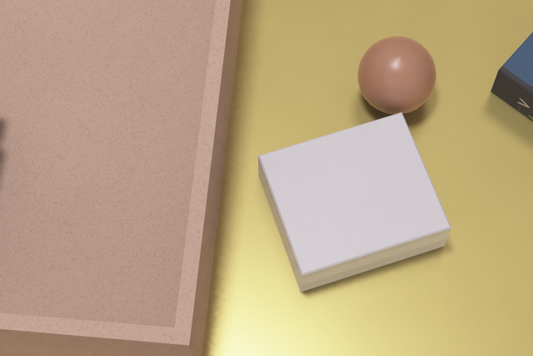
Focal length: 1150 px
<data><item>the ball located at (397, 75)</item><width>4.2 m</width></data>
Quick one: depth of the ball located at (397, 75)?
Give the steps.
4.2 m can't be right, so I'll go by the picture.
Actual size: about 4.2 cm
Opposite edges: (357, 75), (436, 75)
Size in the image = 436 - 357 = 79 px
Depth = focal length * actual size / size in the image = 1150 * 4.2 / 79 = 61.1 cm
